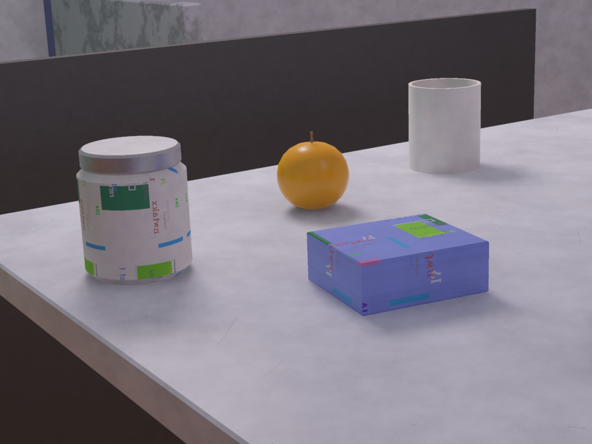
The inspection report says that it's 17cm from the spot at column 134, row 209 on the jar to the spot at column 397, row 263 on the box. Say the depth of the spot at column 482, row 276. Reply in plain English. The distance between the lens and the spot at column 482, row 276 is 63cm.
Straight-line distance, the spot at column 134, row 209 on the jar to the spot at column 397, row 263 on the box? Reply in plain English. From the spot at column 134, row 209 on the jar to the spot at column 397, row 263 on the box it is 17cm.
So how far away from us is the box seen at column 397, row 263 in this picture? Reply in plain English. The camera sees the box seen at column 397, row 263 at a depth of 60.3cm.
